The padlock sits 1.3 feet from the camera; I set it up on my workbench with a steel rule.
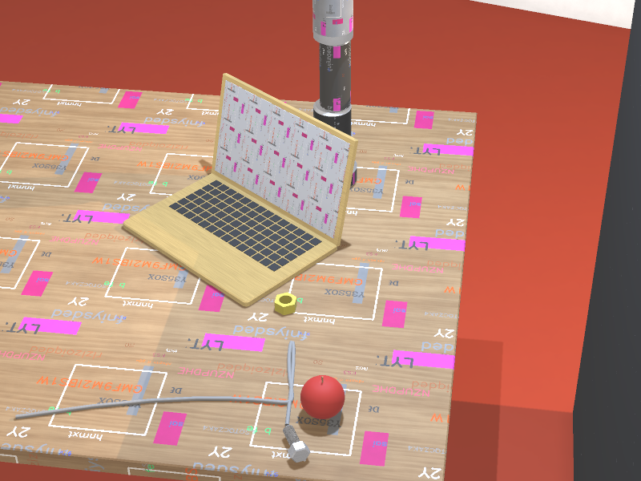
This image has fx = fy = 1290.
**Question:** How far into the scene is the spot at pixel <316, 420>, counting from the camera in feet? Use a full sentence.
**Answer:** Seen from the camera, the spot at pixel <316, 420> lies at a depth of 6 feet.

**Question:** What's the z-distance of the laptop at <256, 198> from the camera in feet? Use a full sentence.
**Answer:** Relative to the camera, the laptop at <256, 198> sits at a depth of 7.4 feet.

